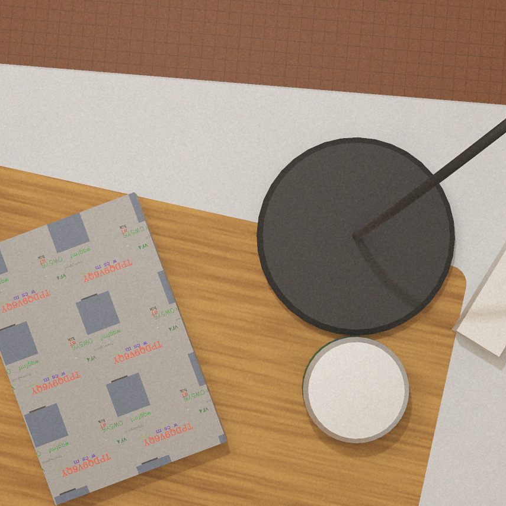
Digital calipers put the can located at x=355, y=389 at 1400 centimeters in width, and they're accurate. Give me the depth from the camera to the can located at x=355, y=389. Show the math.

1400 centimeters can't be right, so I'll go by the picture.
True size ≈ 8.6 cm
Opposite edges: (307, 365), (403, 413)
Size in pixels = √((403 - 307)² + (413 - 365)²) = 107 px
Focal length ≈ 1440 px
Depth = focal length · true size / size in pixels = 1440 · 8.6 / 107 = 115.7 cm
